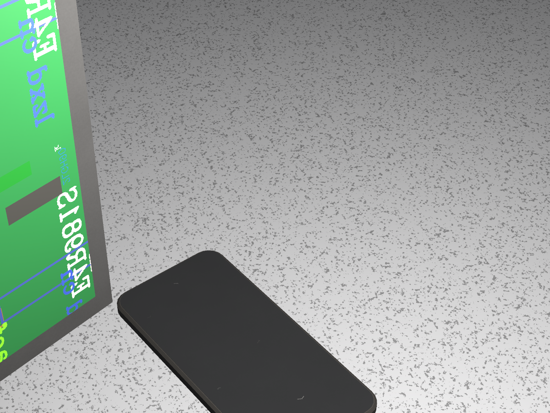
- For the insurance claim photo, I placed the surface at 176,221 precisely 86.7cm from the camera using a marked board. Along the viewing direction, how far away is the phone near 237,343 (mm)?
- roughly 754 mm
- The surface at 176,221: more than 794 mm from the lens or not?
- yes
